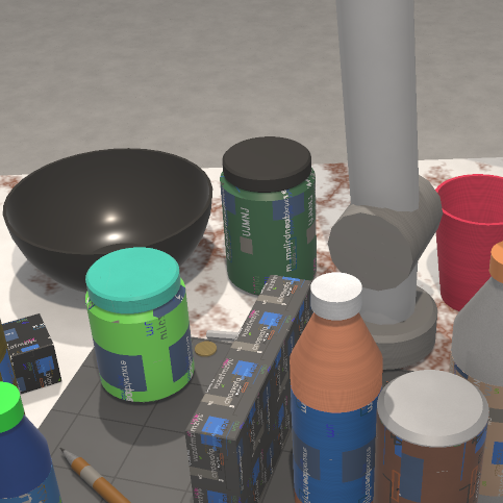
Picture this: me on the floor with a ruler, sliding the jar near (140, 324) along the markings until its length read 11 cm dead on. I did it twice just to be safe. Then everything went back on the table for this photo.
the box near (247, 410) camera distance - 58 cm
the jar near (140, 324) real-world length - 11 cm
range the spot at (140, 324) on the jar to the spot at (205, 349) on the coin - 10 cm
